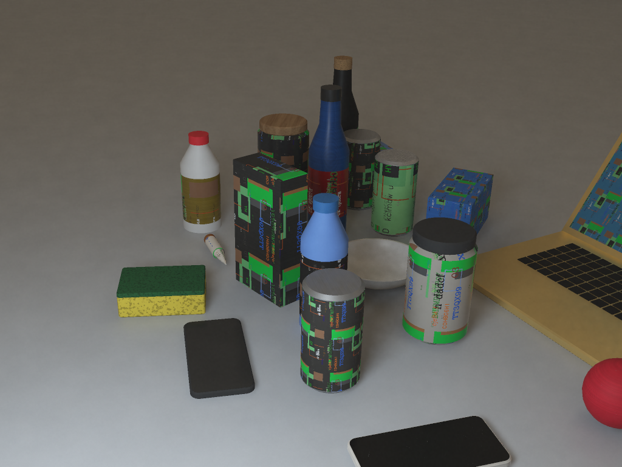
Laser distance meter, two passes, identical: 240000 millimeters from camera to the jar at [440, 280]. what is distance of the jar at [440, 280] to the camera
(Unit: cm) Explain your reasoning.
240000 millimeters can't be right, so I'll go by the picture.
True size ≈ 7.6 cm
Edge pixels: (406, 278), (472, 284)
Size in pixels = √((472 - 406)² + (284 - 278)²) = 66 px
Focal length ≈ 760 px
Distance = focal length · true size / size in pixels = 760 · 7.6 / 66 = 87.5 cm
